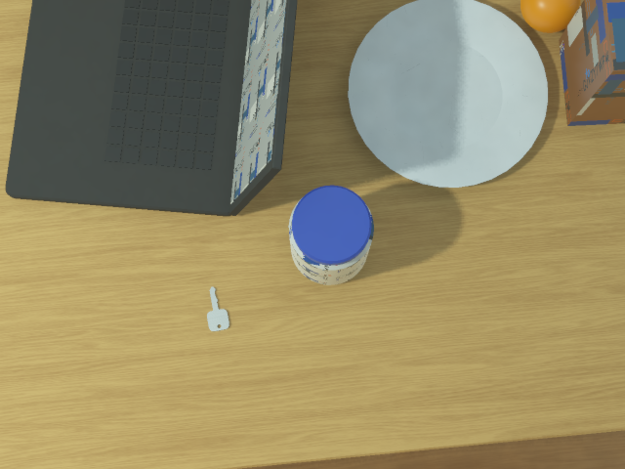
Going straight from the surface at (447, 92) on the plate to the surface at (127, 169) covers 35 cm.
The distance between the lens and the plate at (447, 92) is 110 cm.
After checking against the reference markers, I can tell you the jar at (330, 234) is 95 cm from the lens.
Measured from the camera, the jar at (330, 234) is 95 cm away.
